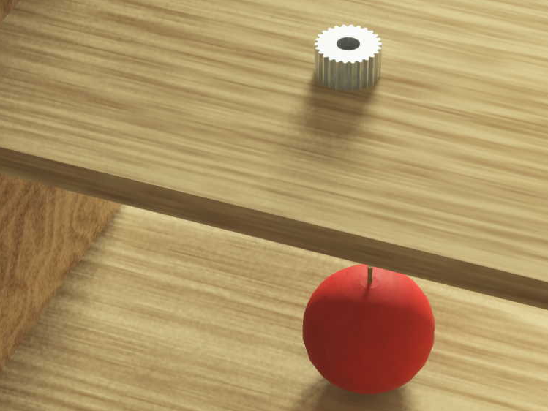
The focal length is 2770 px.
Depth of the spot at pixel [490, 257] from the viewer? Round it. 4 ft.
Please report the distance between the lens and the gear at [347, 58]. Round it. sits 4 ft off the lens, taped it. 4 ft.
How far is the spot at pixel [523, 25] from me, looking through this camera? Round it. 4 ft.
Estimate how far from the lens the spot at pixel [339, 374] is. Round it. 4 ft.
